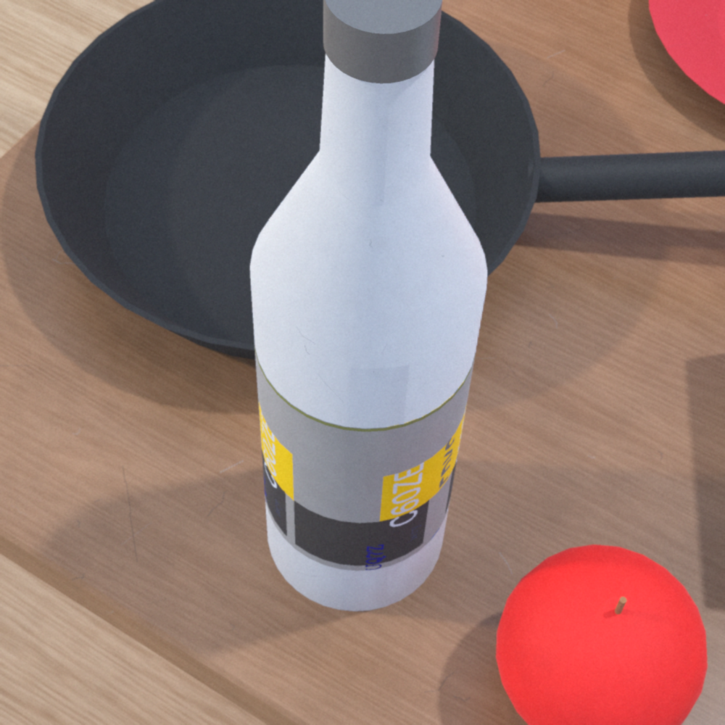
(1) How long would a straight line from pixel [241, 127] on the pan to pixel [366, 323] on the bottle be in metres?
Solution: approx. 0.331 metres
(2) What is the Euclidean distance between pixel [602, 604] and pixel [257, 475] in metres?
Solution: approx. 0.176 metres
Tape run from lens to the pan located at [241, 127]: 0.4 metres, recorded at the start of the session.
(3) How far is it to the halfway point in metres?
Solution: 0.2 metres
